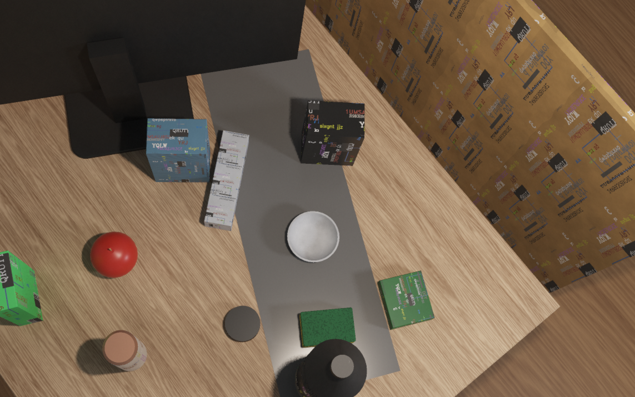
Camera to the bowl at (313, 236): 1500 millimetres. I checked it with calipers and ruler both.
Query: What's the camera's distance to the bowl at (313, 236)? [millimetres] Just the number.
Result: 1500
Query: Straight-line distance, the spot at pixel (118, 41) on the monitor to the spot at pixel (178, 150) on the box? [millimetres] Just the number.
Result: 201
